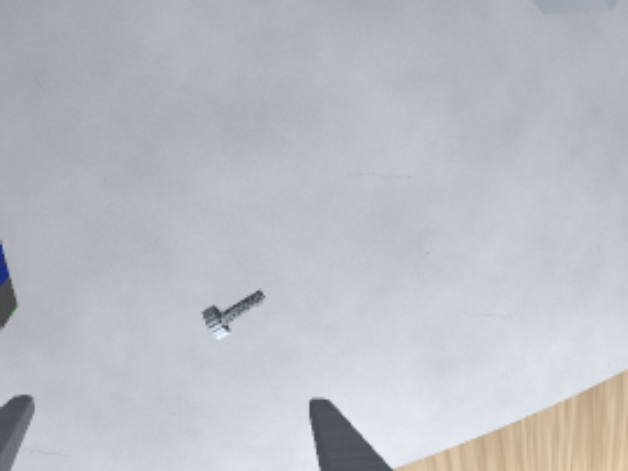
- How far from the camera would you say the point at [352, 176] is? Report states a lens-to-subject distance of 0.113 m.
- 0.113 m
